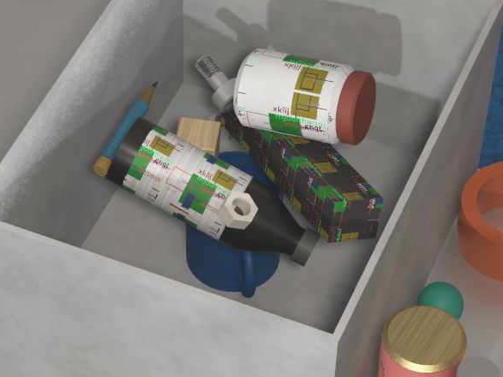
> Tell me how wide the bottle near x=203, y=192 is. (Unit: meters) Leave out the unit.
0.06
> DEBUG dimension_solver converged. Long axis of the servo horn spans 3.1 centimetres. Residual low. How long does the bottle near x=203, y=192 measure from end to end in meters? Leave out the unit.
0.18
